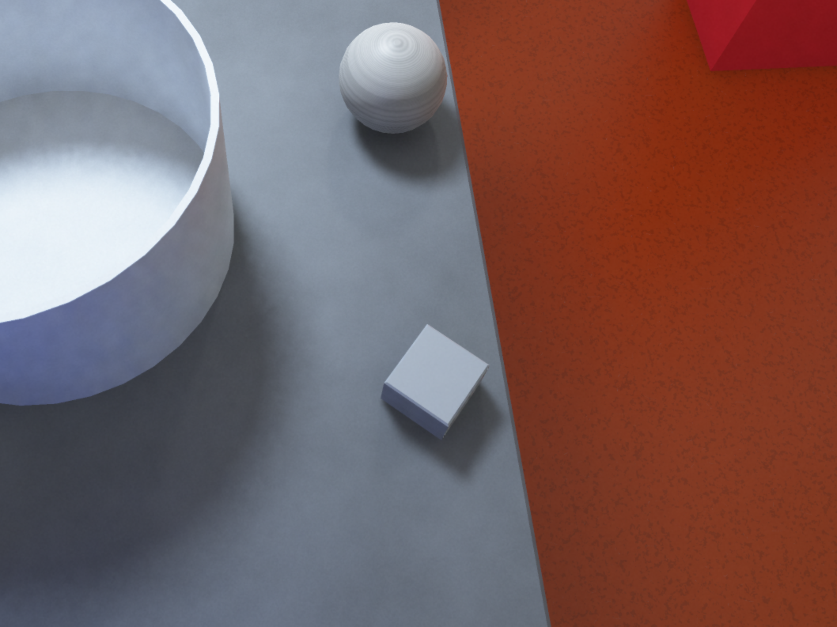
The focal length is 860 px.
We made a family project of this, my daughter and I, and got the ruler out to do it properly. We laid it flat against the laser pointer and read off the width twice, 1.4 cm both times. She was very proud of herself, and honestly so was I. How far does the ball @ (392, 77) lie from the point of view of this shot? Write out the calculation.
True size ≈ 5.1 cm
Edges: (354, 39), (431, 116)
Size in pixels = √((431 − 354)² + (116 − 39)²) = 109 px
Depth = focal length × true size ÷ size in pixels = 860 × 5.1 ÷ 109 = 40.2 cm
